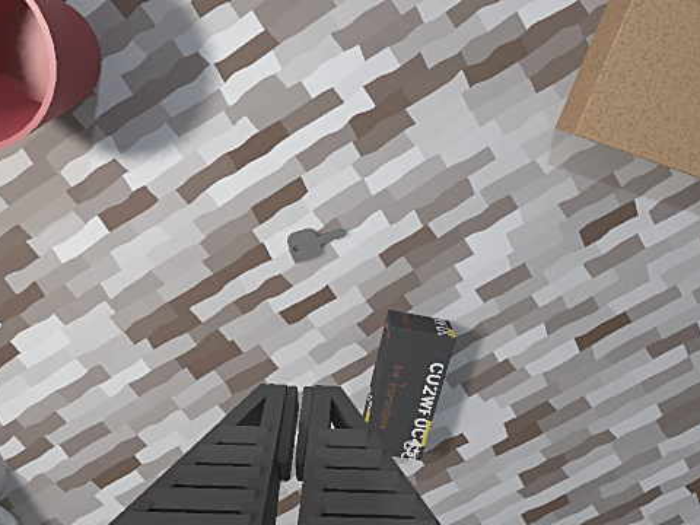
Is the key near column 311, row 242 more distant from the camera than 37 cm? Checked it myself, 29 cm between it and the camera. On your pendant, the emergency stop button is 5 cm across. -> no
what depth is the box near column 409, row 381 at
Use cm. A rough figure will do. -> 29 cm
